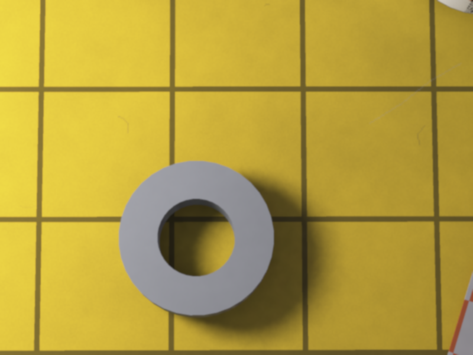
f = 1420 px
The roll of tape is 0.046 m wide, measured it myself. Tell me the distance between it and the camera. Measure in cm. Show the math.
Real size = 4.6 cm, as given
Edge pixels: (119, 239), (273, 239)
Size in the image = 273 − 119 = 154 px
Depth = focal length × real size / size in the image = 1420 × 4.6 / 154 = 42.4 cm
